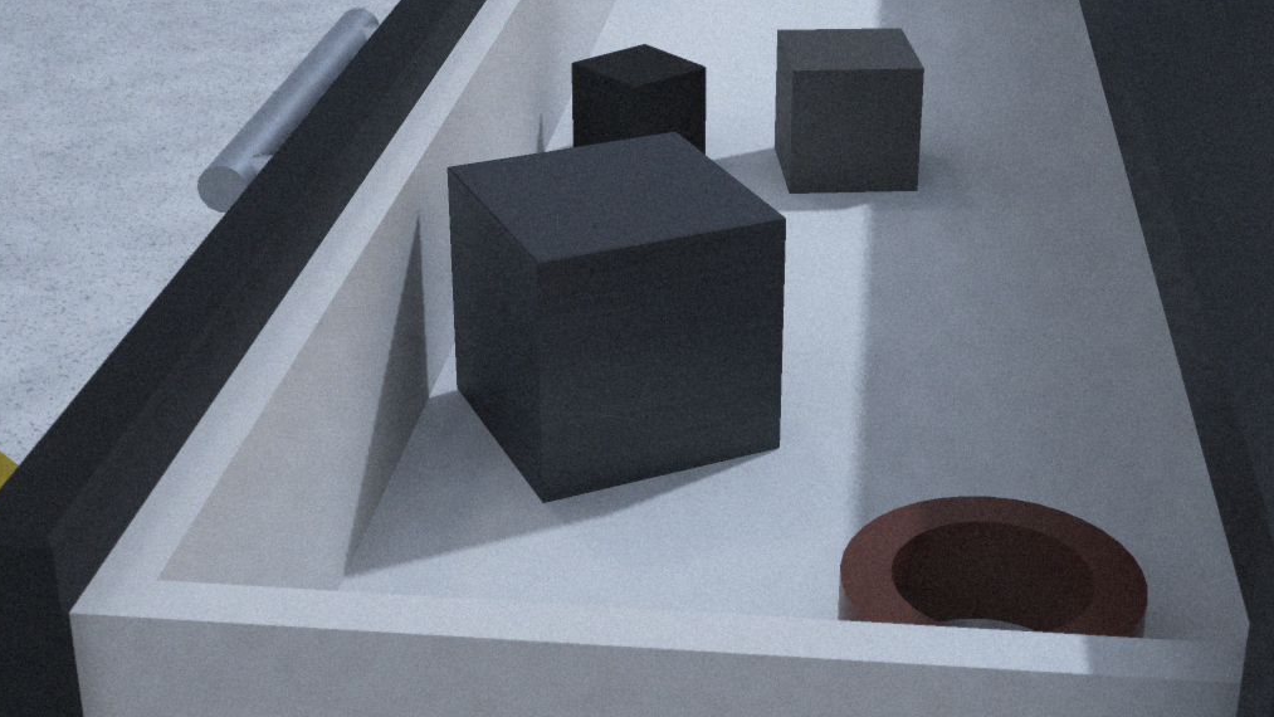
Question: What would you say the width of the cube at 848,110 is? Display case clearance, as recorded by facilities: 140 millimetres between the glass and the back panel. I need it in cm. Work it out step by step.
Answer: Distance from the camera ~ 50.2 cm
Endpoints: (775, 110), (921, 110)
Apparent span = 921 - 775 = 146 px
Focal length ~ 1970 px
Physical span = distance from the camera * apparent span / focal length = 50.2 * 146 / 1970 = 3.7 cm
